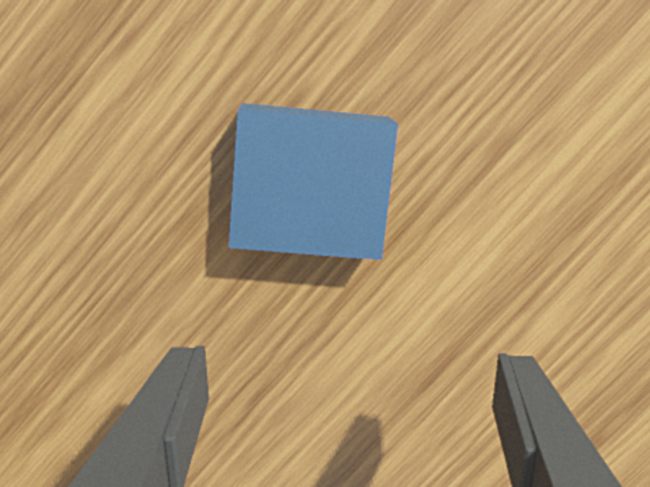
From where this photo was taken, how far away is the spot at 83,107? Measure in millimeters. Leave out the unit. 206
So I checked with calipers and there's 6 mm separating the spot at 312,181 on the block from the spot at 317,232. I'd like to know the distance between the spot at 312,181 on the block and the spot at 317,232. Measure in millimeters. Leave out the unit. 6
